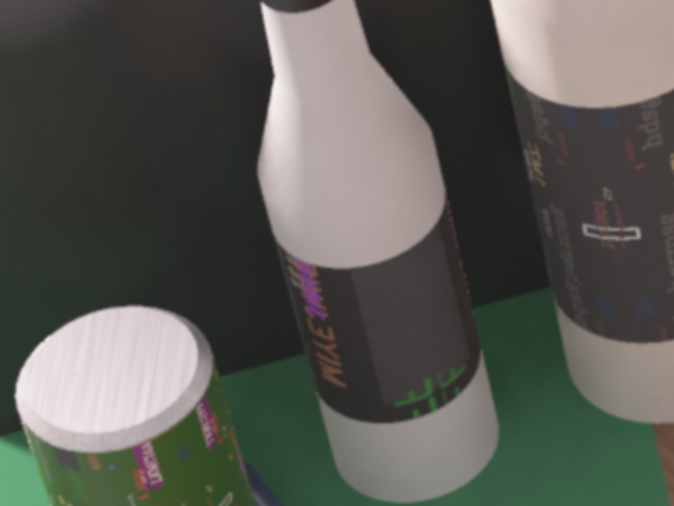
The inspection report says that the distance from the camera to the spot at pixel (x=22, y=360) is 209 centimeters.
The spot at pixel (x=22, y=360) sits 209 centimeters from the camera.
